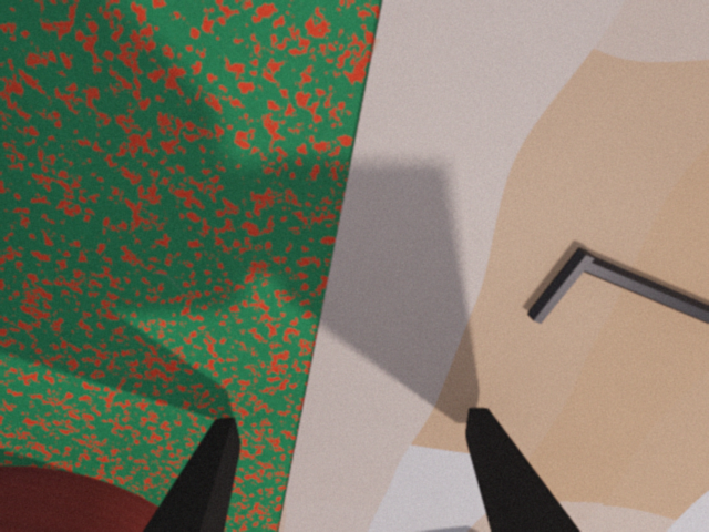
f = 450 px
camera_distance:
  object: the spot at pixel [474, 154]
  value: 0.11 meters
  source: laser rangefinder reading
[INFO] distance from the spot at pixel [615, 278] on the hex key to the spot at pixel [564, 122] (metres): 0.05
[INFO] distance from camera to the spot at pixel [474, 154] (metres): 0.11
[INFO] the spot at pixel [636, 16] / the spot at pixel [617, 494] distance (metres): 0.18
